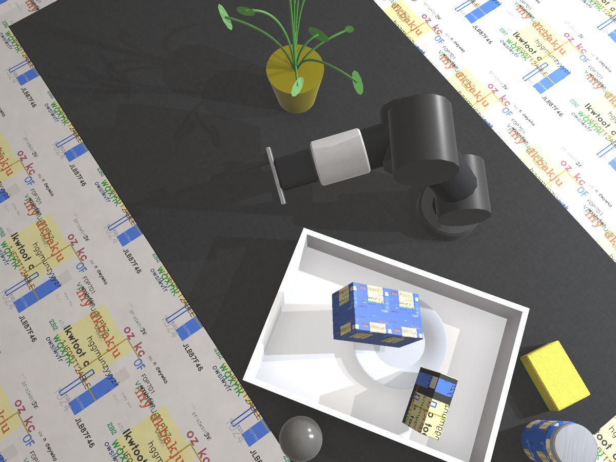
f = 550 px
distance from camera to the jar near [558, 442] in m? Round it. 0.75
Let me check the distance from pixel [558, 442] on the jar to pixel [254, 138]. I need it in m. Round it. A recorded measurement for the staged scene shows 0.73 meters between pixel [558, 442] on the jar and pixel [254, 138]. 0.73
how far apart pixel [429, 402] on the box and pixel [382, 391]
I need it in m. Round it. 0.11
